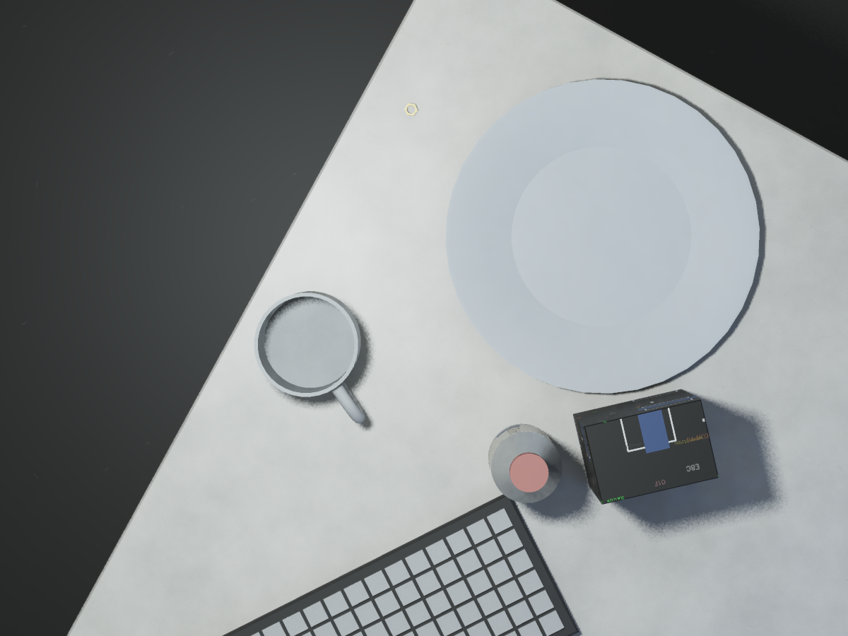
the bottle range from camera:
2.03m
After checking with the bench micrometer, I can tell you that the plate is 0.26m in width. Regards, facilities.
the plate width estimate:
0.26m
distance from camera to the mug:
2.2m
